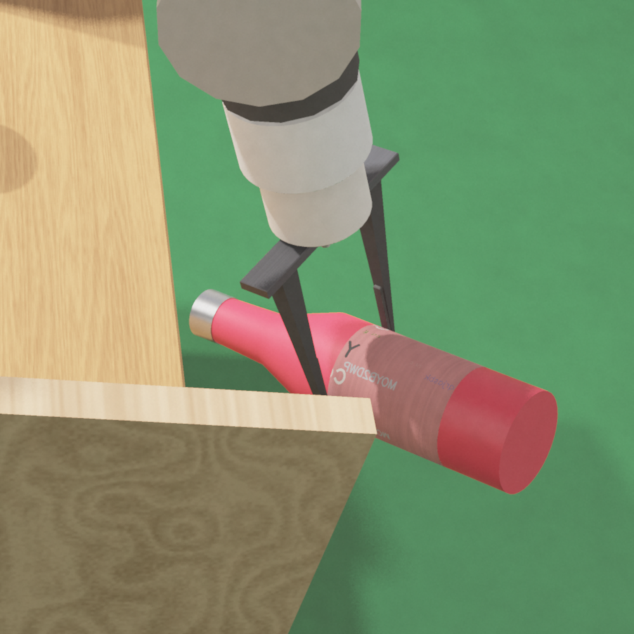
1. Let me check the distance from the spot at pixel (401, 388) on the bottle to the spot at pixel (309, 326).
6.4 cm
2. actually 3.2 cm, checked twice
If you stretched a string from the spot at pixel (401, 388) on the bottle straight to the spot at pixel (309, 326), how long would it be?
3.2 cm
